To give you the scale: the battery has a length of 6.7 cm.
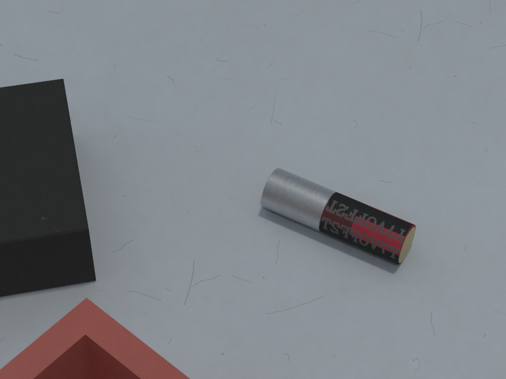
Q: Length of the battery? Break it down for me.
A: Actual size = 6.7 cm, as given
No estimate is needed, so the answer is 6.7 cm.
